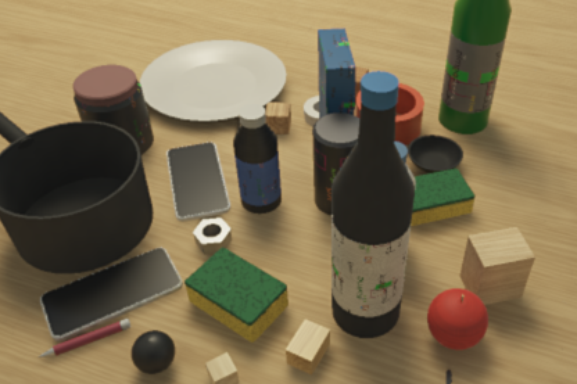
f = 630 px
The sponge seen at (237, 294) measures 0.067 metres across.
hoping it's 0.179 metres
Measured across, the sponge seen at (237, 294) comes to 0.067 metres.
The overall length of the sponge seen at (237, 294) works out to 0.1 metres.
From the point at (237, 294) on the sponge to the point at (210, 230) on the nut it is 0.132 metres.
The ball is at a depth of 0.609 metres.
